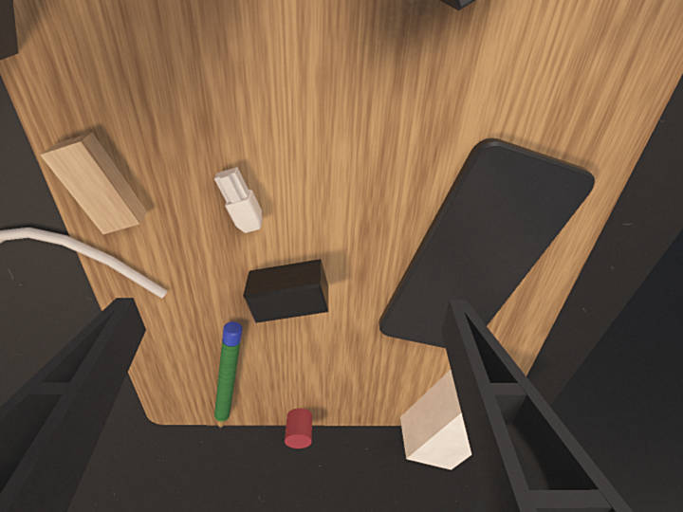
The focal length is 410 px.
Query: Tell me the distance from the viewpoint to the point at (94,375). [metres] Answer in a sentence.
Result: The distance between the lens and the point at (94,375) is 0.088 meters.
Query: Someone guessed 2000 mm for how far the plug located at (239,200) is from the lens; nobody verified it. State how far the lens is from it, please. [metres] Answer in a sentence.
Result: The camera is separated from the plug located at (239,200) by 0.216 meters.
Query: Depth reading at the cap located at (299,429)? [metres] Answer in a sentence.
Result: The z-distance from the camera to the cap located at (299,429) is 0.338 meters.
